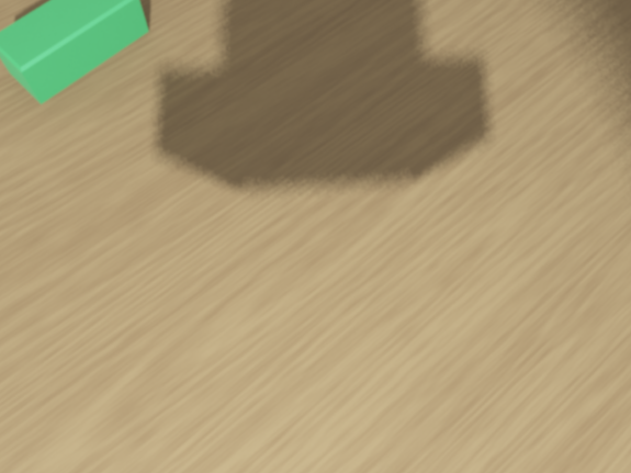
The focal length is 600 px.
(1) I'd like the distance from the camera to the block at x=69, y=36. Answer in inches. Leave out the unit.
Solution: 12.3
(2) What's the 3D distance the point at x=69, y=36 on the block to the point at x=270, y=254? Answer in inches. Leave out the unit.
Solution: 6.1
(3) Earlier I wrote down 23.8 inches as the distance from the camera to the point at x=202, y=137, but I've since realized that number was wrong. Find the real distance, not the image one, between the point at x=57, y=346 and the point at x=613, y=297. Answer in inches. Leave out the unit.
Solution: 10.7
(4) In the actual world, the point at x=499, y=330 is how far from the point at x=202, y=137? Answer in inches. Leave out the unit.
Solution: 7.3
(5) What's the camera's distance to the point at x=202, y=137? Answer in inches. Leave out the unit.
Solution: 12.8
